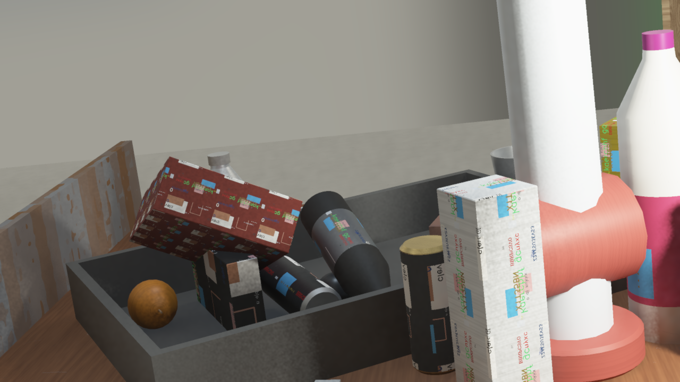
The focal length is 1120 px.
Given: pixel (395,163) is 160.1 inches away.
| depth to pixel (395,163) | 160.1 inches |
